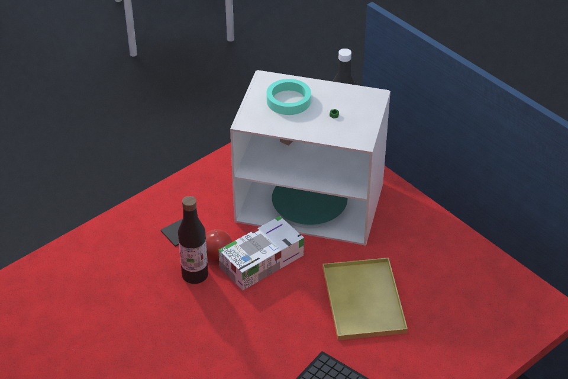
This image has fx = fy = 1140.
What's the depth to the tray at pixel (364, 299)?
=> About 253 cm from the camera.
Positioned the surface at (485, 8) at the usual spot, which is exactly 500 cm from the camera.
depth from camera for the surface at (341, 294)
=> Depth: 278 cm.
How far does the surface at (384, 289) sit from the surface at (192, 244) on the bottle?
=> I get 49 cm.
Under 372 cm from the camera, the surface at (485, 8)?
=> no
